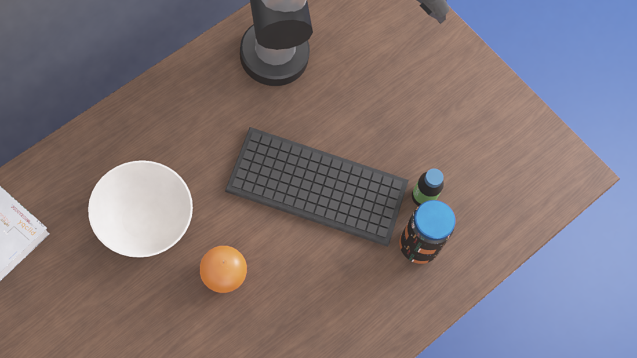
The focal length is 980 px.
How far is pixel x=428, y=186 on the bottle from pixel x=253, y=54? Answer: 1.3 ft
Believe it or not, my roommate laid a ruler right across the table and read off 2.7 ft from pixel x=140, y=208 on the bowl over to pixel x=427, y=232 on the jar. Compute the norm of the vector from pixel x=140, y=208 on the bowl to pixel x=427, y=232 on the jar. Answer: 2.7 ft
